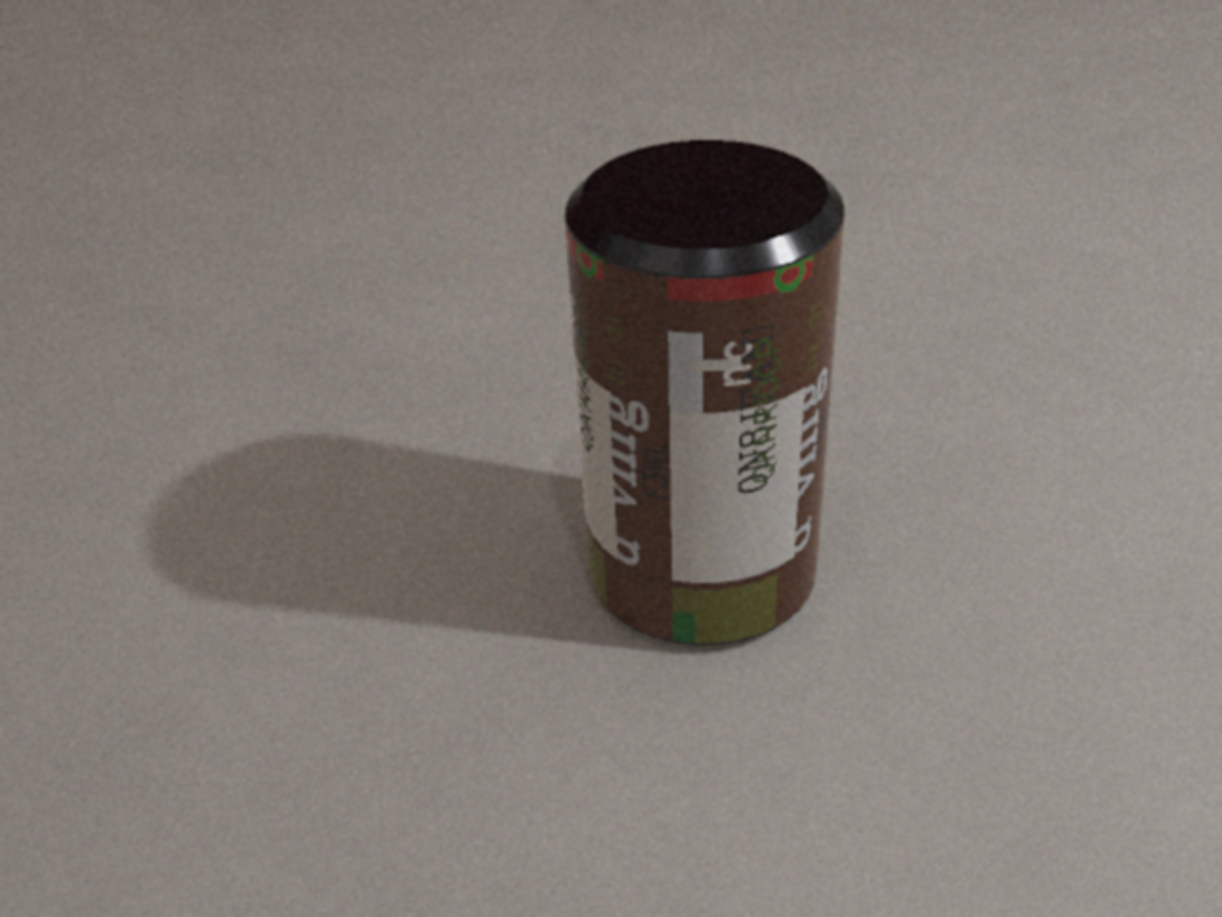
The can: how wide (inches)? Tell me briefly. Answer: 2.5 inches wide.
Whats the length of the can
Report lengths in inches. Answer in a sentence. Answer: It's 5.2 inches long.
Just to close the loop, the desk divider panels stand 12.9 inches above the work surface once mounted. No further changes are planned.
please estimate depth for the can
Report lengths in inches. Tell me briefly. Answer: 11.6 inches or so.
